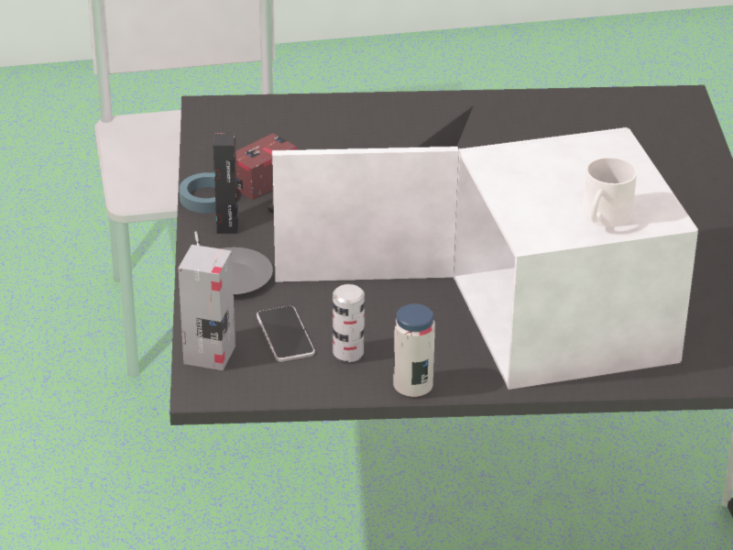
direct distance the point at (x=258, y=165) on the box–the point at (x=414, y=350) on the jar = 0.68 meters
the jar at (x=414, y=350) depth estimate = 3.3 meters
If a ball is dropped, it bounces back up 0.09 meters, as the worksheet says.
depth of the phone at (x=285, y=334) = 3.49 meters
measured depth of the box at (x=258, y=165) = 3.81 meters
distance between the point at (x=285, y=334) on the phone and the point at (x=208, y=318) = 0.18 meters
